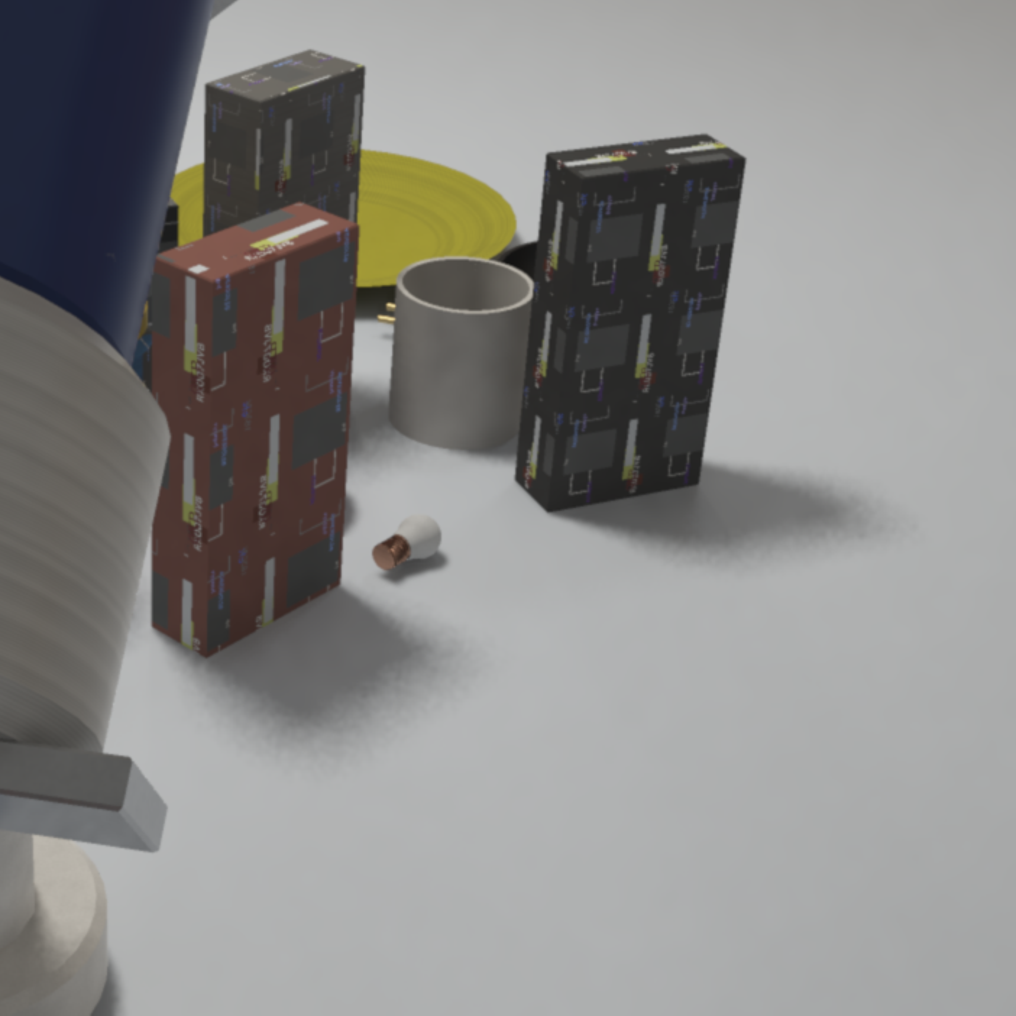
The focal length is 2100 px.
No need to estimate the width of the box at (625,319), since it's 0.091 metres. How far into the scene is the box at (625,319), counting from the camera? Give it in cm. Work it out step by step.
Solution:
Real size = 9.1 cm (given)
Edge pixels: (531, 313), (720, 331)
Size in pixels = sqrt((720 - 531)**2 + (331 - 313)**2) = 190 px
Distance from the camera = focal length * real size / size in pixels = 2100 * 9.1 / 190 = 100.6 cm
